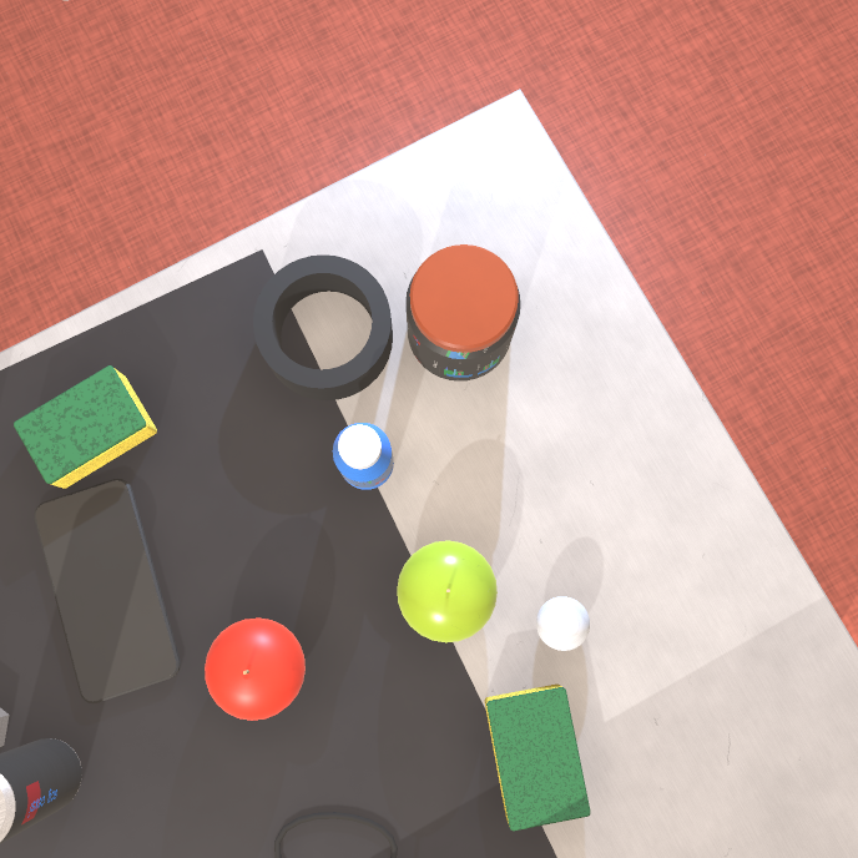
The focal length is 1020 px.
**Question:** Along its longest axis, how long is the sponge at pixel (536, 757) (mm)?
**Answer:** 93 millimeters.

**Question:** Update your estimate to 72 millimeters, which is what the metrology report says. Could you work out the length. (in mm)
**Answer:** 72 millimeters.

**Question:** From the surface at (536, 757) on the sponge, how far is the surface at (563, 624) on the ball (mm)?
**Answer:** 74 millimeters.

